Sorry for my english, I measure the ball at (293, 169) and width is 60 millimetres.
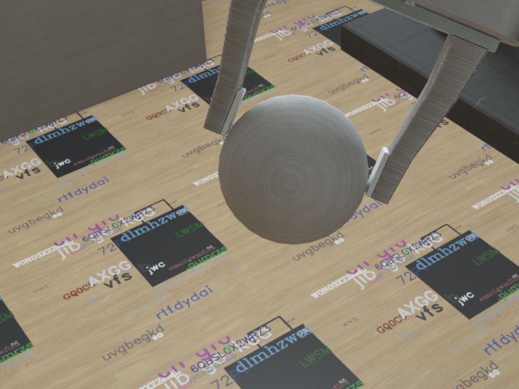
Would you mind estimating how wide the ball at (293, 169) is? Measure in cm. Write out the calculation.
Actual size ~ 6.0 cm (as stated)
So the width is 6.0 cm.
